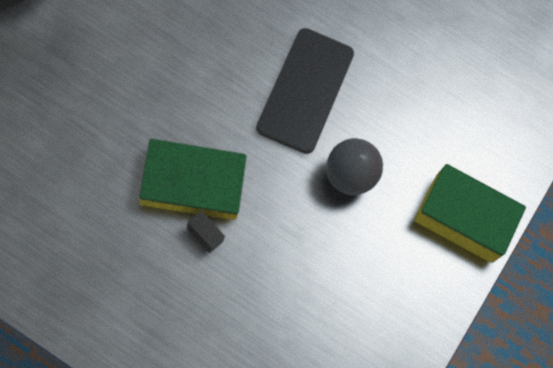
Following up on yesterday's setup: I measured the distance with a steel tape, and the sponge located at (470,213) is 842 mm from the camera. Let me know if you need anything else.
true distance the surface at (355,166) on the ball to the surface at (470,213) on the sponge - 117 mm
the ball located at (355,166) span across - 50 mm
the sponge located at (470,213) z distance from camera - 842 mm
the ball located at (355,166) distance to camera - 820 mm
